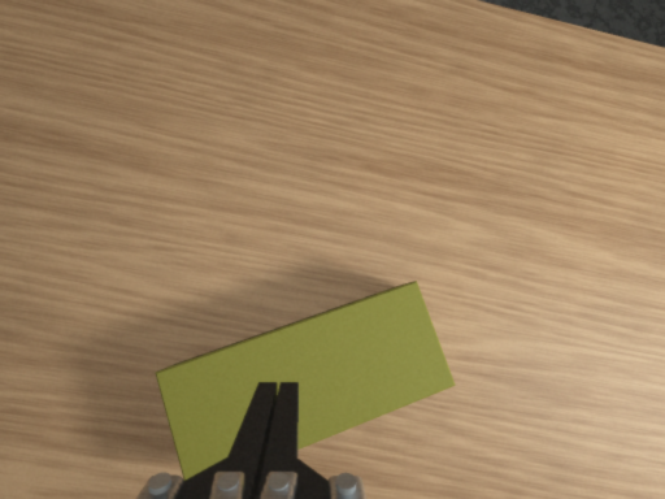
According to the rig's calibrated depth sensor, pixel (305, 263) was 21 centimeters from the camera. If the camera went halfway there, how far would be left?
10.5 centimeters
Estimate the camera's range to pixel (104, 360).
19 centimeters
